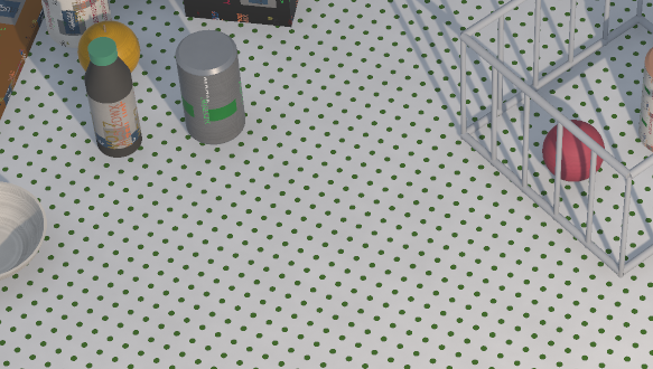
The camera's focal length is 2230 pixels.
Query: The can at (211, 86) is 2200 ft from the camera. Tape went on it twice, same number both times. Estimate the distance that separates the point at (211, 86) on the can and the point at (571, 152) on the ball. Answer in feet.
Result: approx 1.3 ft
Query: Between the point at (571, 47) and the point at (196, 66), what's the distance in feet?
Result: My estimate is 1.4 ft.
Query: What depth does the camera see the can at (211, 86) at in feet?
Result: I think there's been a mix-up: it looks like 7.8 ft, not 2200 ft.
